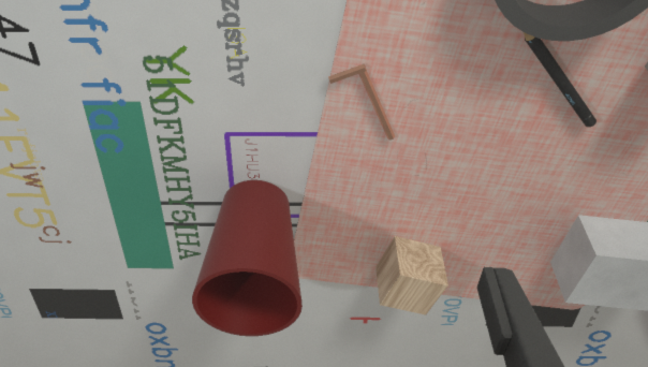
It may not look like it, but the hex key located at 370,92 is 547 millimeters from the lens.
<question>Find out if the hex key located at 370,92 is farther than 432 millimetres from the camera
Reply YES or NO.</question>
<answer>YES.</answer>
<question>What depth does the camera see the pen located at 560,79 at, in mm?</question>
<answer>538 millimetres.</answer>
